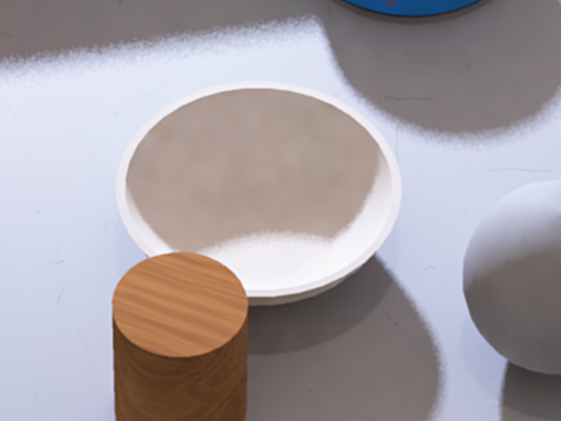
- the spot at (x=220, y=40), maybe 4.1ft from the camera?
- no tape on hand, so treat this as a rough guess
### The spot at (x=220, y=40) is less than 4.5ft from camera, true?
No.

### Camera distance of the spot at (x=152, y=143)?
About 5.2ft.

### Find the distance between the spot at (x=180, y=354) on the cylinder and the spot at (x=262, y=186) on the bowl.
About 0.4ft.

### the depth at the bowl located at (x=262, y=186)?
About 5.2ft.

